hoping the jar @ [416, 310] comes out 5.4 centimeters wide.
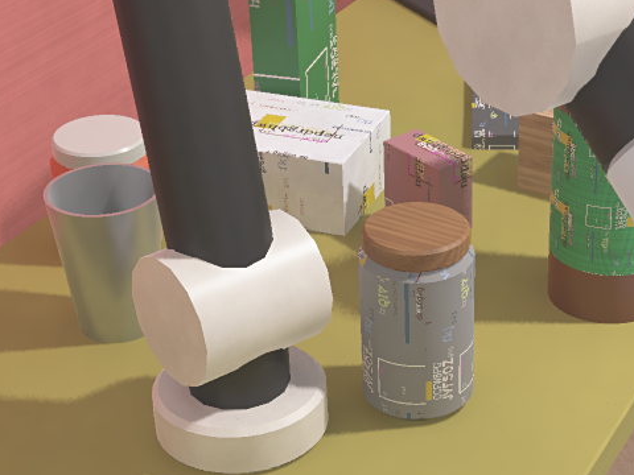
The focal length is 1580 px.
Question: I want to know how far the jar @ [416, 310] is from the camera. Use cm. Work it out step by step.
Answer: Physical size: about 7.1 cm
Edge pixels: (361, 311), (473, 311)
Apparent size = 473 - 361 = 112 px
Distance from the camera = focal length * physical size / apparent size = 1580 * 7.1 / 112 = 100.2 cm
